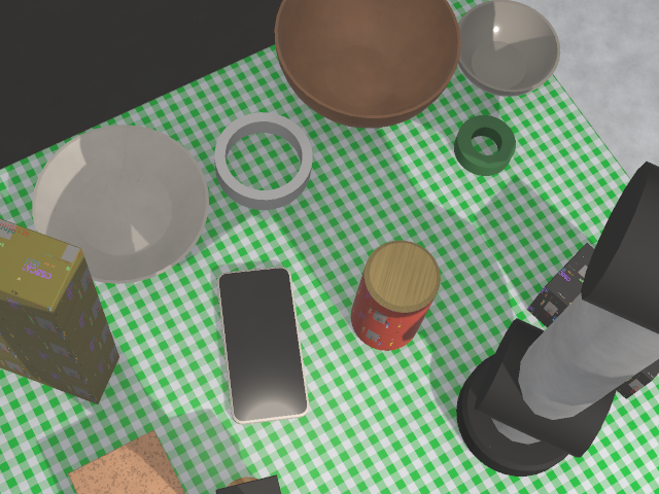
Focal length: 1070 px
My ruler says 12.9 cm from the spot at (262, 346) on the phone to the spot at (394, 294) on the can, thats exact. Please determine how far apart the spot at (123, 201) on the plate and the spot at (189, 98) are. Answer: About 10.9 cm.
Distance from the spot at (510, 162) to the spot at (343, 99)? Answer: About 15 cm.
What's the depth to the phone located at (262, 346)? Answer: About 81.3 cm.
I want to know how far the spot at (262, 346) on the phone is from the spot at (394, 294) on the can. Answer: 12.9 cm.
